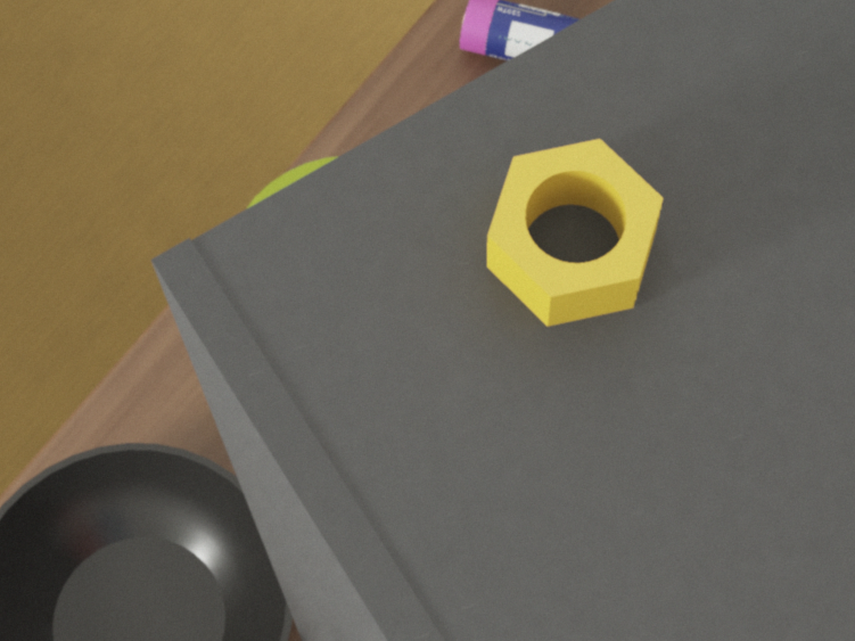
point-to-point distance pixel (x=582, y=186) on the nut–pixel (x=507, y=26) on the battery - 47 cm
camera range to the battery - 87 cm
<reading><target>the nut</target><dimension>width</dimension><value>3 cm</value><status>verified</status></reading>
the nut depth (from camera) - 38 cm
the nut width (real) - 3 cm
